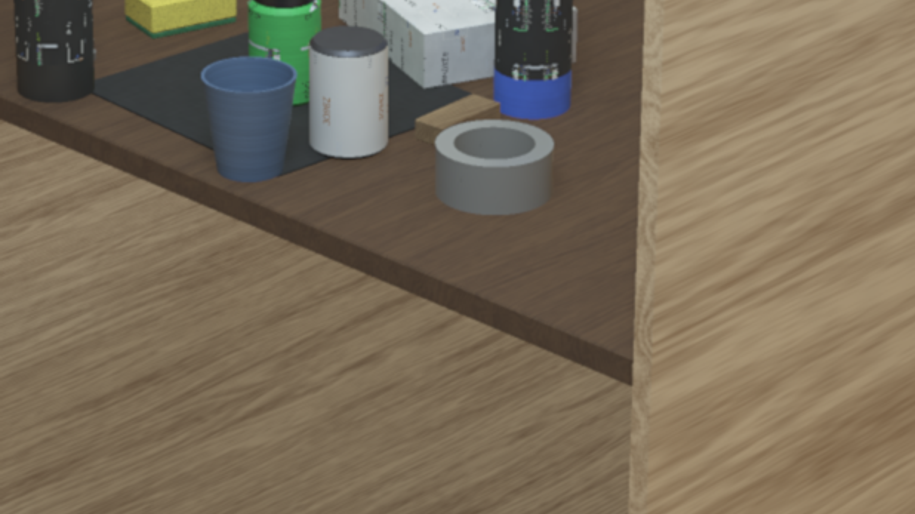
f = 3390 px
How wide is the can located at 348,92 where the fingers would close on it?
Around 0.07 meters
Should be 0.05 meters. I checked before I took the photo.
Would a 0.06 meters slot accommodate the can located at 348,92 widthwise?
Yes
